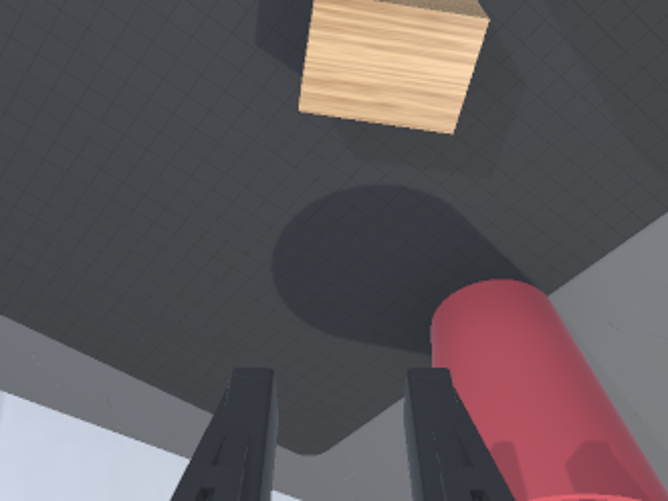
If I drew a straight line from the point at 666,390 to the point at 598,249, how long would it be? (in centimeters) roughly 12.1 centimetres
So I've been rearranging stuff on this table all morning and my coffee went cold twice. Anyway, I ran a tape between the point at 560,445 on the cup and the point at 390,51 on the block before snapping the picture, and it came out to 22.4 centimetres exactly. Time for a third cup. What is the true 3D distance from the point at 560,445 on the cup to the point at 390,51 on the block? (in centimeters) 22.4 centimetres
